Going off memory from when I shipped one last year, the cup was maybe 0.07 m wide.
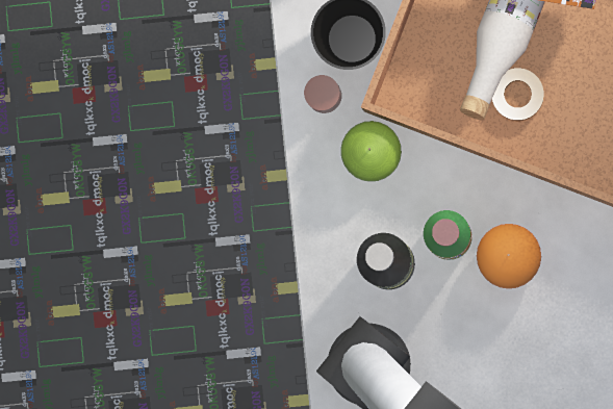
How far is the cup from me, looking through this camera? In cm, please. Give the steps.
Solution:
Actual span ~ 8.5 cm
Endpoints: (321, 58), (374, 6)
Span in pixels = sqrt((374 - 321)**2 + (58 - 6)**2) = 74 px
Focal length ~ 3890 px
Distance = focal length * actual span / span in pixels = 3890 * 8.5 / 74 = 446.8 cm
